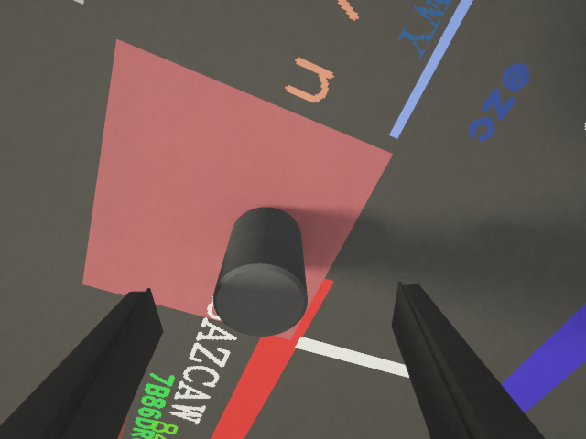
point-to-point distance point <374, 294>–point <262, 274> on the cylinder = 76 mm
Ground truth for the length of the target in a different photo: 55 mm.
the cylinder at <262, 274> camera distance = 94 mm
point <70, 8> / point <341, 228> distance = 116 mm
